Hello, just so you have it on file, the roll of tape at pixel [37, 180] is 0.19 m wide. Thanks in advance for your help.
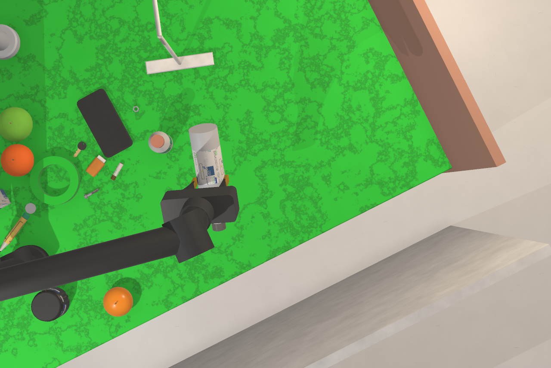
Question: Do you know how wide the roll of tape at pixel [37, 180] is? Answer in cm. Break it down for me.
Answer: Actual size = 19.0 cm (your figure)
Answer: 19.0 cm
